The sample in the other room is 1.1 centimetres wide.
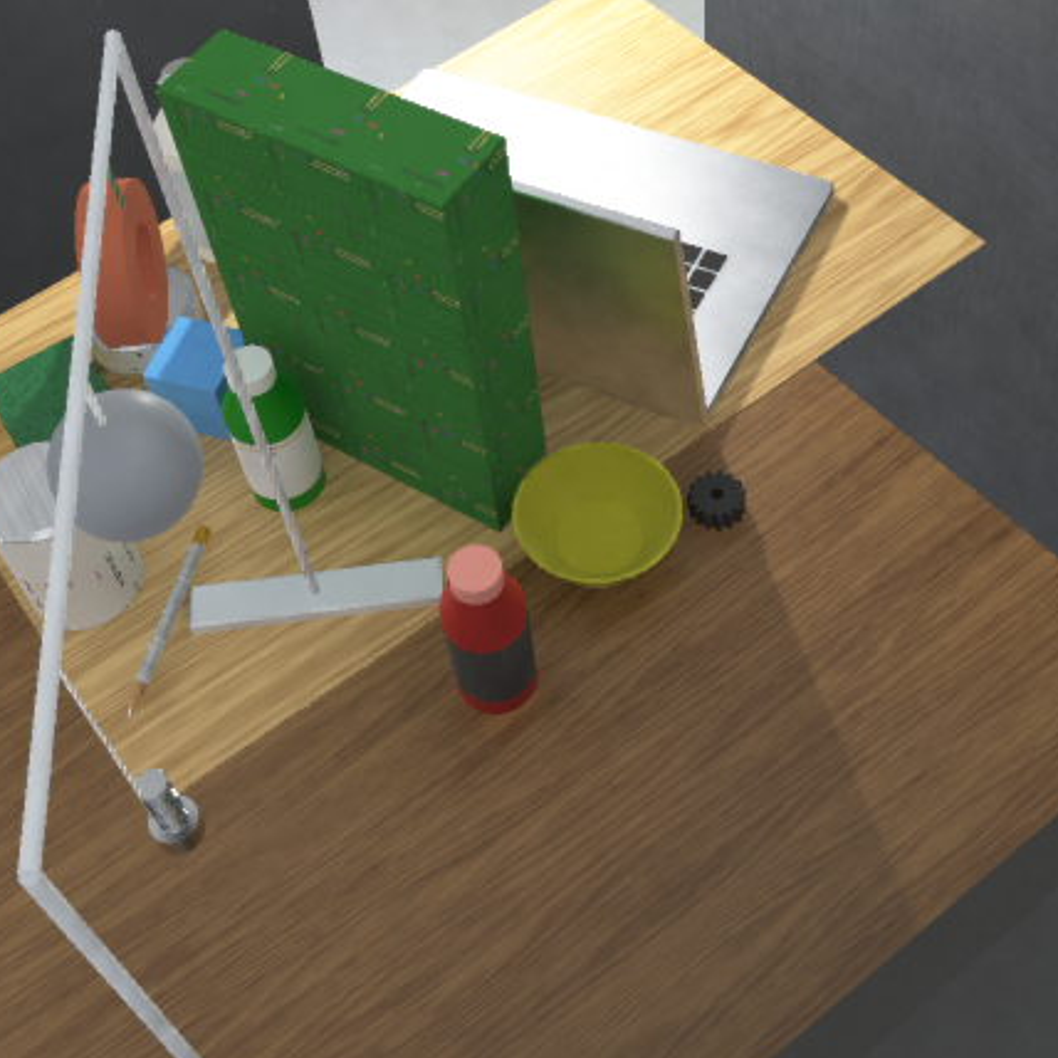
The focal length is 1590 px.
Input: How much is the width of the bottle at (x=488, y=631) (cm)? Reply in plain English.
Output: Somewhere near 4.6 centimetres.
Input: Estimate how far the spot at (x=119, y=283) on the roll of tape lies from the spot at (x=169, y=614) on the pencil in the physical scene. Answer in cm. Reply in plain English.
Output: It comes to 41.7 centimetres.
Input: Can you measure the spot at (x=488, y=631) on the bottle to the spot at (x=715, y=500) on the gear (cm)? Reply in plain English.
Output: I'd say 20.2 centimetres.
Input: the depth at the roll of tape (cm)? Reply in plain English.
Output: 62.8 centimetres or so.
